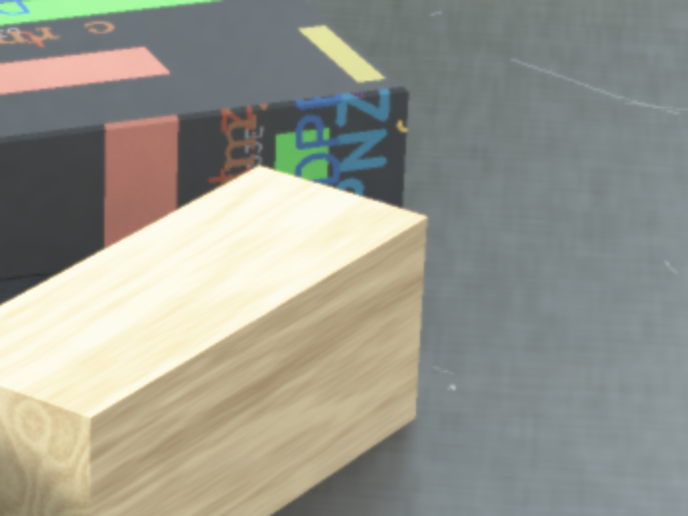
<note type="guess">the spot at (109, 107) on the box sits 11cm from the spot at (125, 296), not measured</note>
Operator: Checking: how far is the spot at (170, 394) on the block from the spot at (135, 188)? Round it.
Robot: 12cm
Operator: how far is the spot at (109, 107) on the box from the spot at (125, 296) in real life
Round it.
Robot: 10cm
